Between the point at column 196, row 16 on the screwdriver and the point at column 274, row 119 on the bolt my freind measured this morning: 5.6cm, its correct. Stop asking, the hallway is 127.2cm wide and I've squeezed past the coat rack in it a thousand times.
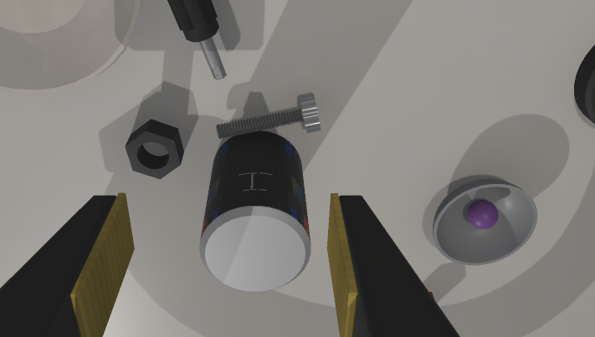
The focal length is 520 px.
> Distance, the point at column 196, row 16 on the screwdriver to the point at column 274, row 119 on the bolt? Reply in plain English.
Straight line: 5.6cm.
